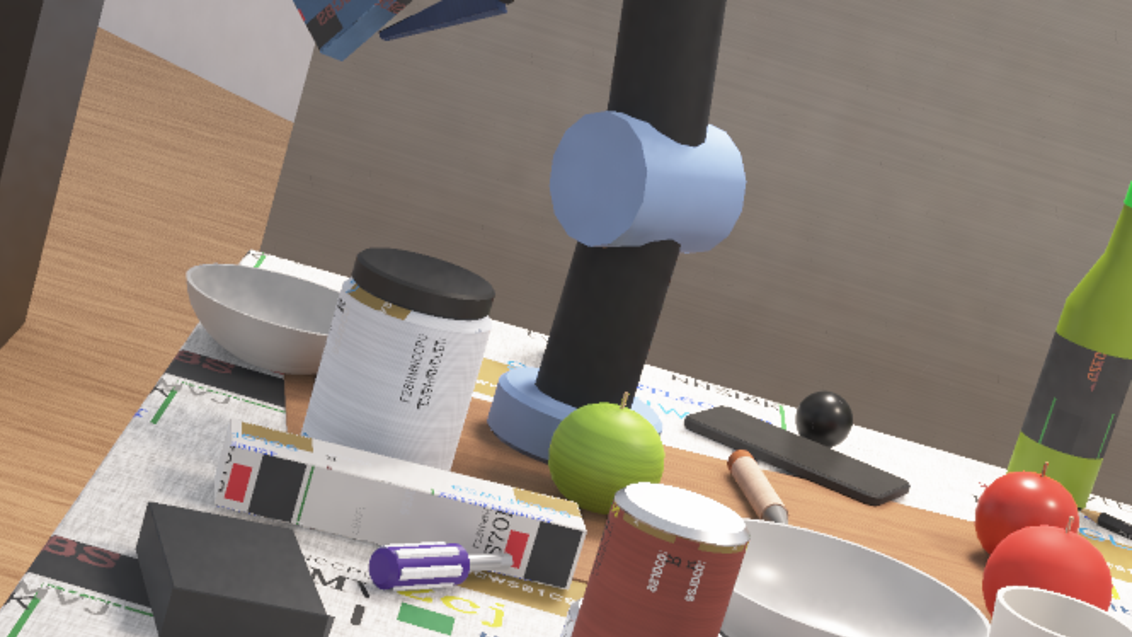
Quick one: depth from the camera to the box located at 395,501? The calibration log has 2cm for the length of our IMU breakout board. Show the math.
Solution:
Real size ≈ 20.0 cm
Edge pixels: (220, 461), (580, 548)
Apparent size = √((580 - 220)² + (548 - 461)²) = 370 px
Focal length ≈ 2970 px
Distance = focal length × real size / apparent size = 2970 × 20.0 / 370 = 160.5 cm
